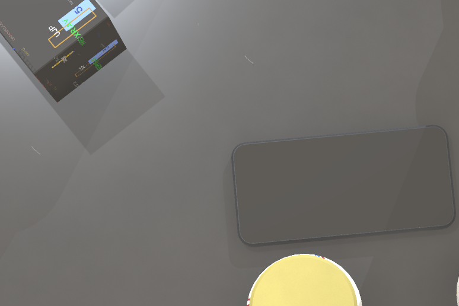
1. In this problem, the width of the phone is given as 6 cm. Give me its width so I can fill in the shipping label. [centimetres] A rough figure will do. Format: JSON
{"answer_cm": 6}
